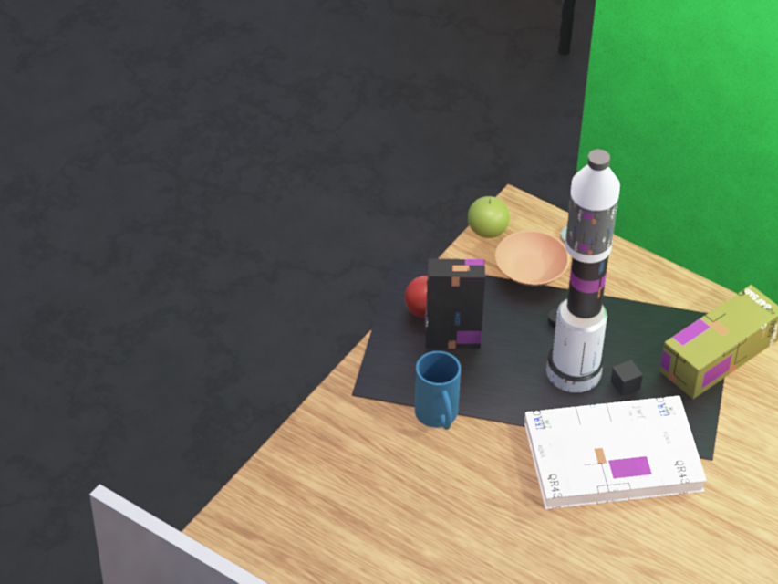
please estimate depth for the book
3.01 m.
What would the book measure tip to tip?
0.24 m.
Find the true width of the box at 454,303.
0.09 m.
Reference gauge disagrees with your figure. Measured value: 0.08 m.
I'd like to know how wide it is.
0.08 m.
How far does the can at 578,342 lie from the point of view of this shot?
2.82 m.
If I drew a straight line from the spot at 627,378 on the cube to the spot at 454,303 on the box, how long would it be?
0.27 m.
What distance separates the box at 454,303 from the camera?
2.88 m.
